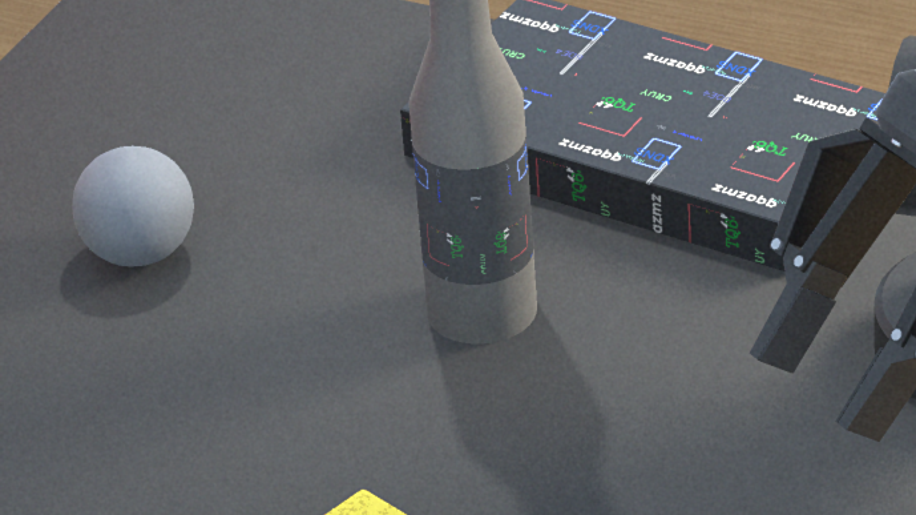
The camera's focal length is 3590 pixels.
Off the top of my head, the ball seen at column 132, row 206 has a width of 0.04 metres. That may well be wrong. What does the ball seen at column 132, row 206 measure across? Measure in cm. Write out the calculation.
Depth ≈ 196.7 cm
Edge pixels: (72, 206), (193, 206)
Apparent span = 193 − 72 = 121 px
True span = depth × apparent span / focal length = 196.7 × 121 / 3590 = 6.6 cm
